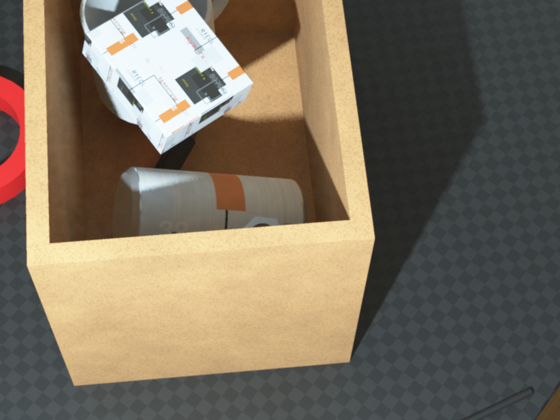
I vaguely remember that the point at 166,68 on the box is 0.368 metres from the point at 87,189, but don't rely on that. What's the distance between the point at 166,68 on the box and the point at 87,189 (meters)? 0.193 metres.
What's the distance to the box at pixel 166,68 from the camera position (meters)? 0.854 metres.
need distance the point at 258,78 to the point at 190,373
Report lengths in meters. 0.254 metres.
